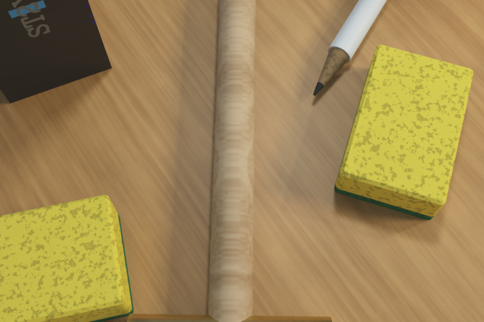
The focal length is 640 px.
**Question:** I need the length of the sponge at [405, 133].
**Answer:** Somewhere around 9.9 cm.

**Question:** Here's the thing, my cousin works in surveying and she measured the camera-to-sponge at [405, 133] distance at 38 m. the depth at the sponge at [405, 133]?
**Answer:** I think there's been a mix-up: it looks like 38 cm, not 38 m.

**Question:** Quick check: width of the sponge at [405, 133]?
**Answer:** That'd be about 6.2 cm.

